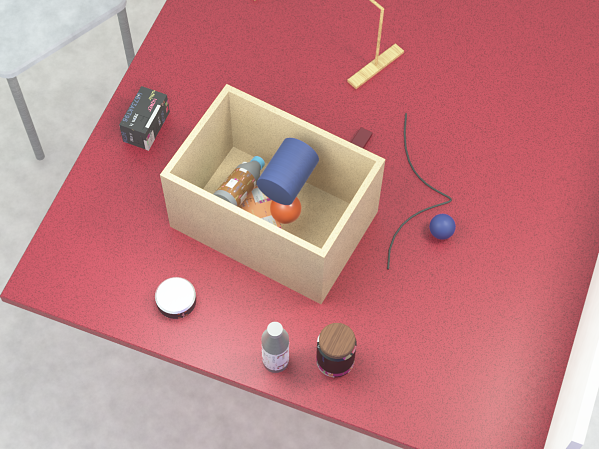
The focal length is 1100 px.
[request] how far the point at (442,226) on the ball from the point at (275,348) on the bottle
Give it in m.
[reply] ~0.48 m.
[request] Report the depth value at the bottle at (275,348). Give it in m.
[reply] ~2.16 m.
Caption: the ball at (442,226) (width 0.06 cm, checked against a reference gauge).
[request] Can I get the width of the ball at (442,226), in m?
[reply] Roughly 0.06 m. The 0.06 cm figure must have the wrong number or unit.
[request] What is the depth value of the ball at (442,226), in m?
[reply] ~2.37 m.
